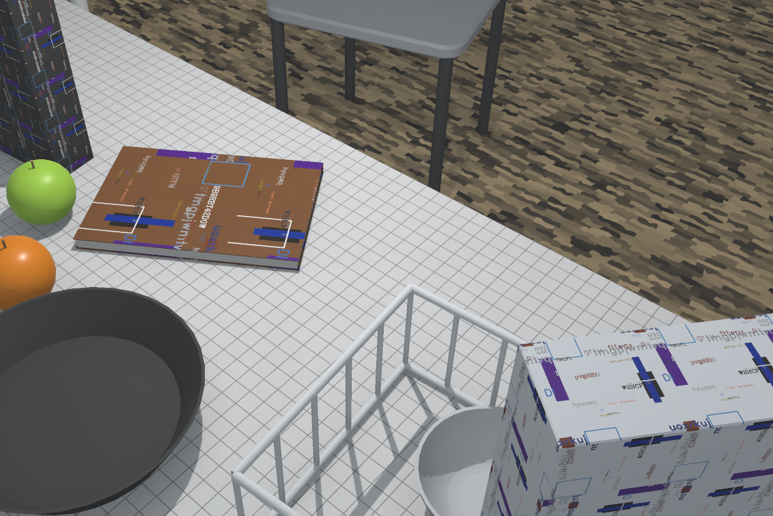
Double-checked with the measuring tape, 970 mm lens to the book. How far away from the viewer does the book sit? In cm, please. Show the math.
Depth = 97.0 cm (from the question)
Answer: 97.0 cm
